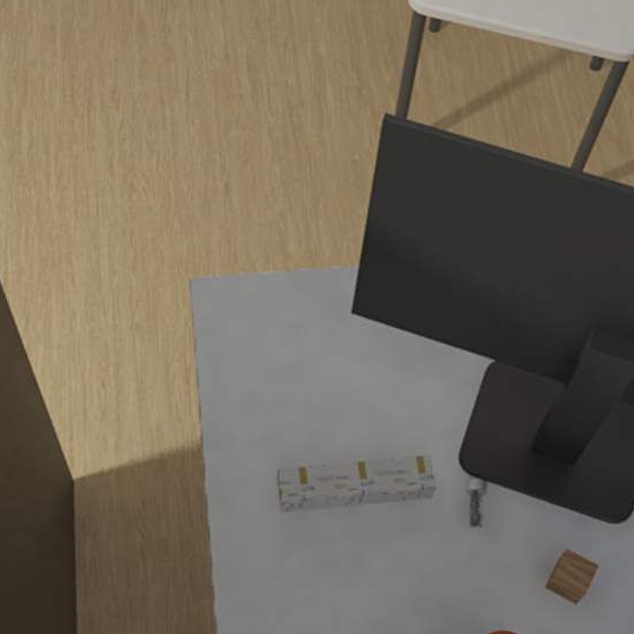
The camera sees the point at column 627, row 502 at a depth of 139.8 centimetres.
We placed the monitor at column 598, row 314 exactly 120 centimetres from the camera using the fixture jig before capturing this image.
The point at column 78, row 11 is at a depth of 275.1 centimetres.
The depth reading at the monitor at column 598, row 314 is 120 centimetres.
